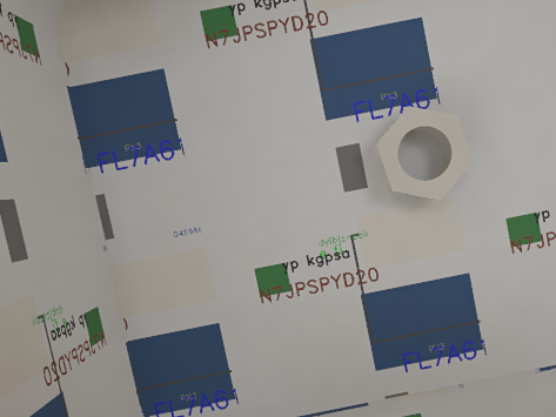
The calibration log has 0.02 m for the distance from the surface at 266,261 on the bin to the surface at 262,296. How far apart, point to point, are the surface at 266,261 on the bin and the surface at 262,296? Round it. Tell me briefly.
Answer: According to the information above, 0.02 m.
